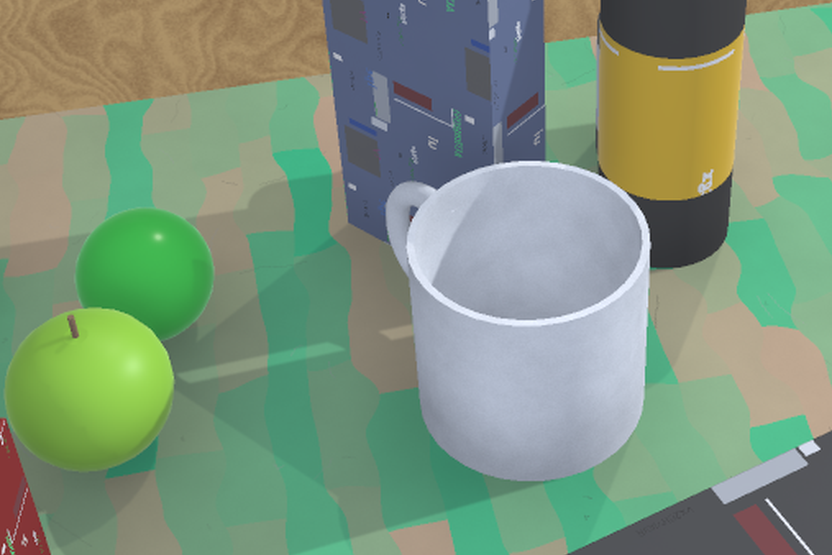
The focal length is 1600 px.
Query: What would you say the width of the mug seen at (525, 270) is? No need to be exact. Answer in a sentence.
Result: My estimate is 9cm.
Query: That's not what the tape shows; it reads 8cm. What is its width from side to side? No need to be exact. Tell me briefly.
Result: Based on your figure, 8cm.
